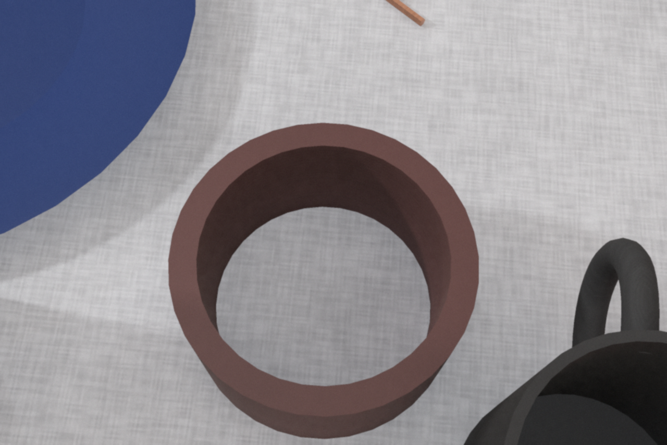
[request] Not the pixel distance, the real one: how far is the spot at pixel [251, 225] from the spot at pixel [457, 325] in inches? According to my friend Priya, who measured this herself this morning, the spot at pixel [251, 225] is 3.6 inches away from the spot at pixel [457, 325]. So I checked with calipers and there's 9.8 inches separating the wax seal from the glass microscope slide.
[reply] 3.6 inches
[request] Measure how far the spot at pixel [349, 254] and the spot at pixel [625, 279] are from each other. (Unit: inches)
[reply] approx. 4.1 inches
